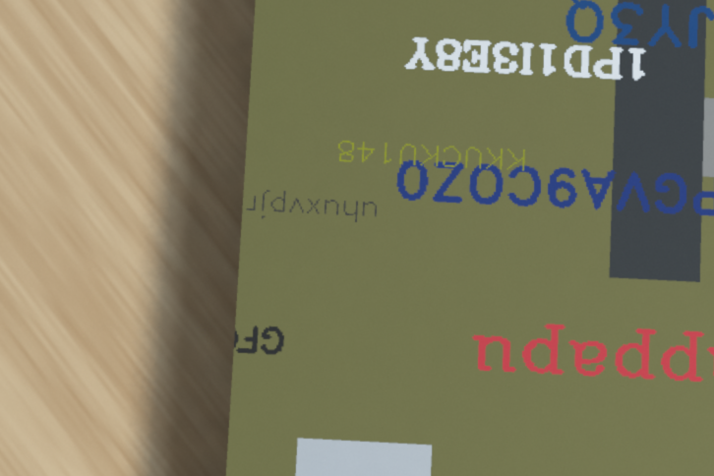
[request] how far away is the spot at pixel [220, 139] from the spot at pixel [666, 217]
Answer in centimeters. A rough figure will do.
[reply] 8 centimeters
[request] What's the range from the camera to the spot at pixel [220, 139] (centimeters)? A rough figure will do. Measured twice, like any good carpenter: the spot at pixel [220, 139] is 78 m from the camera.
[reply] About 78 centimeters, going by the photo. Is 78 m a typo?
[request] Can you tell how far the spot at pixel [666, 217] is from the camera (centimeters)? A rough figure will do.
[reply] 76 centimeters
